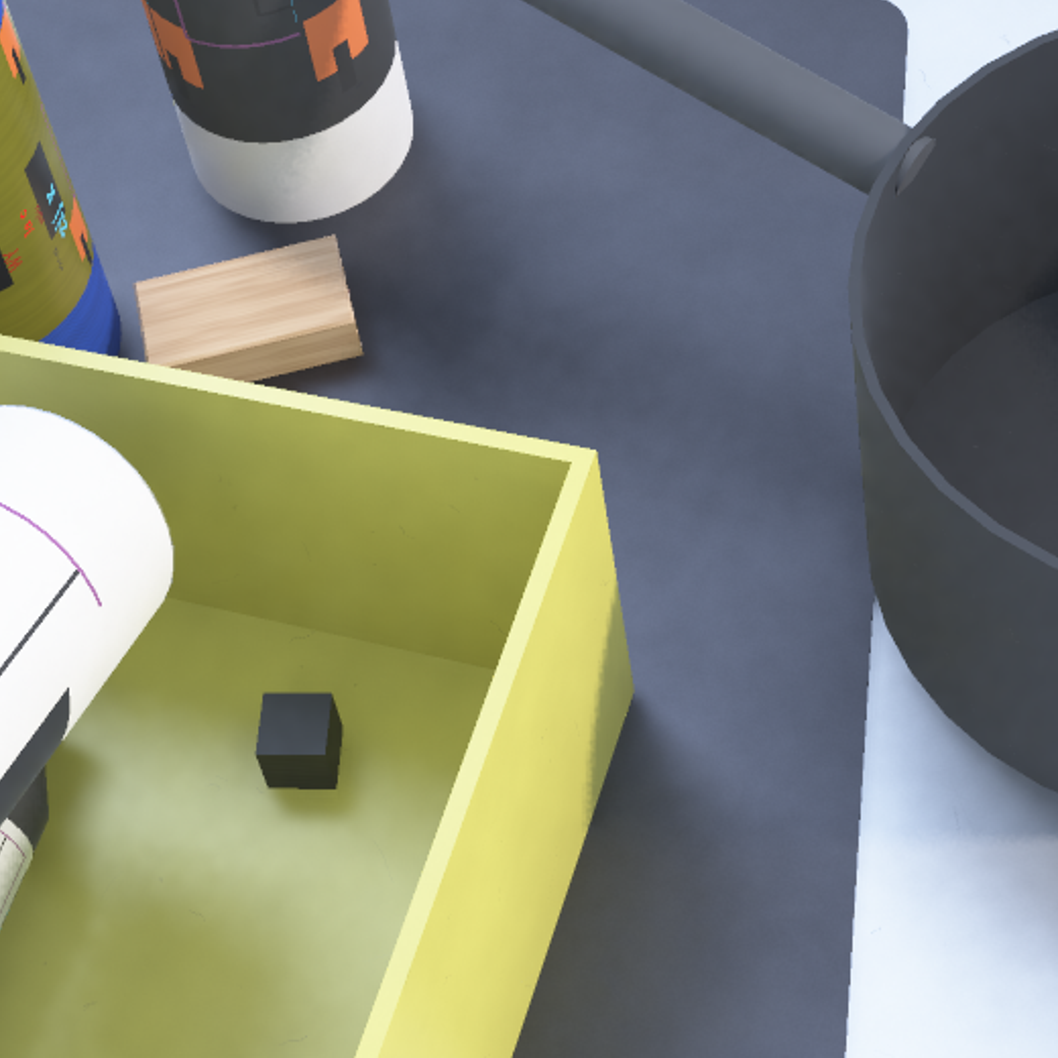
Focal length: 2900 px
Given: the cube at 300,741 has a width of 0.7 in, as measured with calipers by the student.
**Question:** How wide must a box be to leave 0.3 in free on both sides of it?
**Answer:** That would be 1.3 in.

